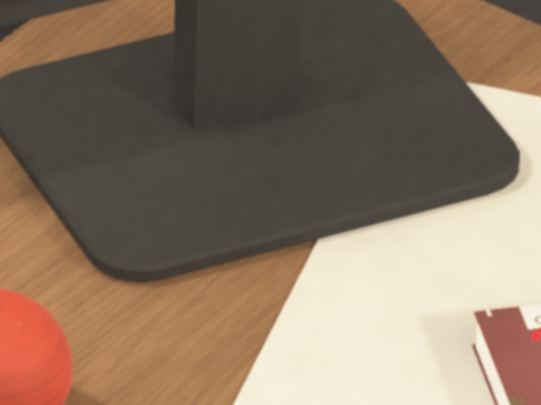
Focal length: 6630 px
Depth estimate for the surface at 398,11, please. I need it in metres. Around 3.22 m.
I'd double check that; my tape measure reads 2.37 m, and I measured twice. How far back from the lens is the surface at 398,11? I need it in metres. 2.37 m from the camera.
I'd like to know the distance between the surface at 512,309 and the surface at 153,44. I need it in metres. It comes to 0.2 m.
